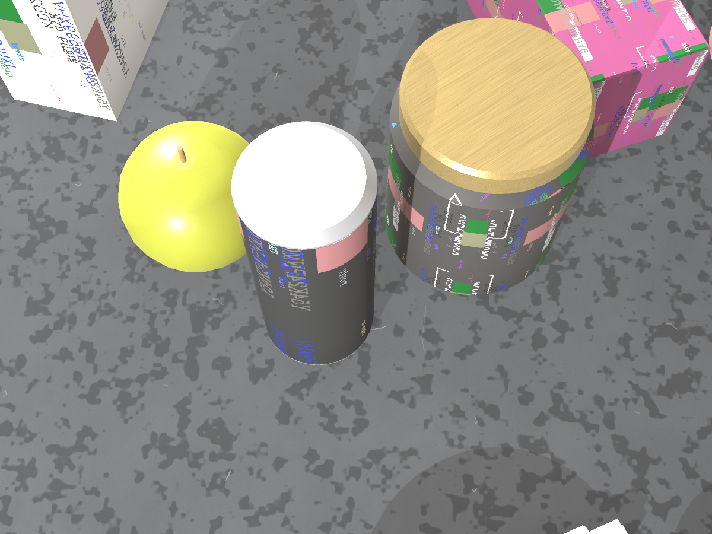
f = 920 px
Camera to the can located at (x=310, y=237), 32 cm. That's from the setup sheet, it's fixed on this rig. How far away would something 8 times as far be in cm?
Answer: 256 cm
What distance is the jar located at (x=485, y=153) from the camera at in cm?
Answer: 35.7 cm
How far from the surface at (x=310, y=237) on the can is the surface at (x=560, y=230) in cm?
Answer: 19.2 cm
